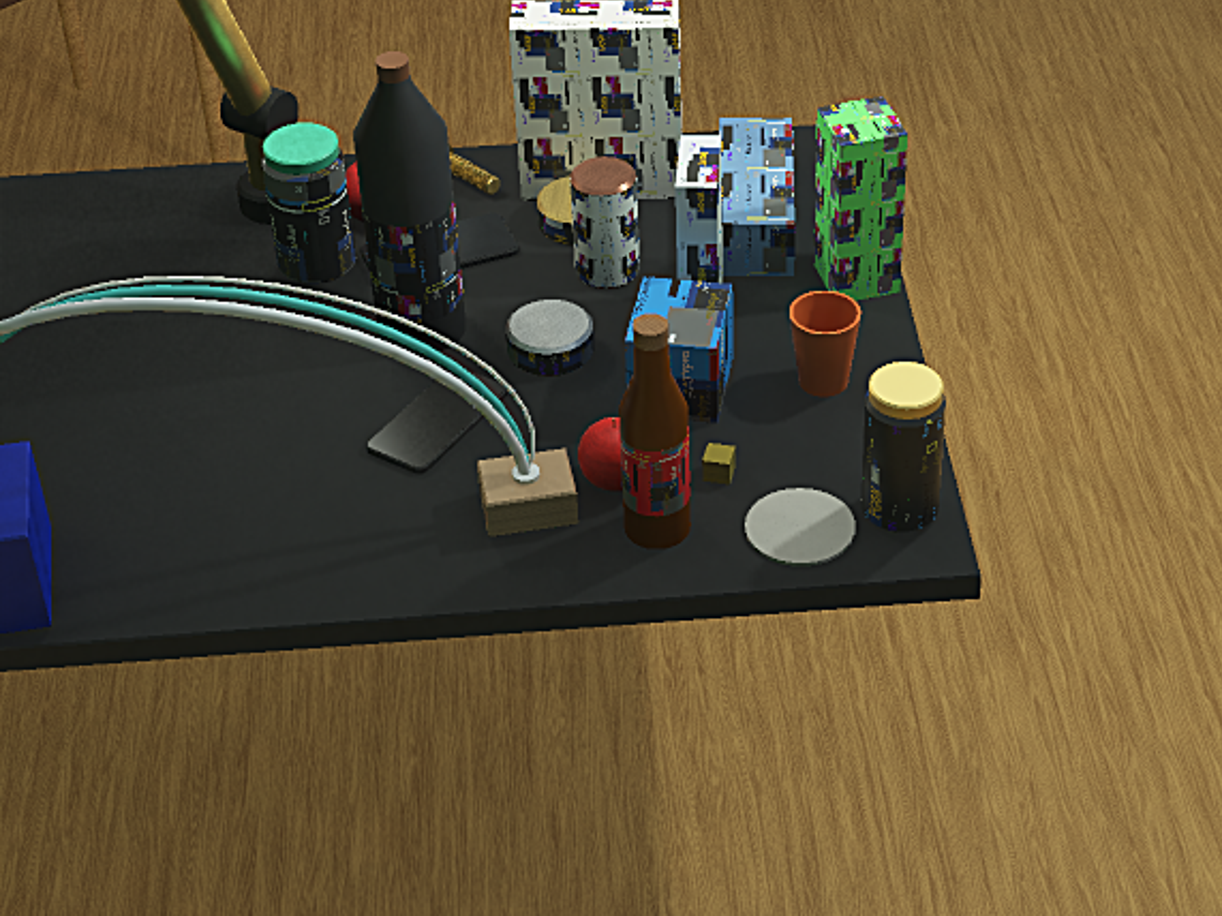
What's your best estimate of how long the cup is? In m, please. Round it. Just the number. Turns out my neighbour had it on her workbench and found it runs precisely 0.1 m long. 0.1
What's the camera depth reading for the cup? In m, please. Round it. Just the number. 2.3
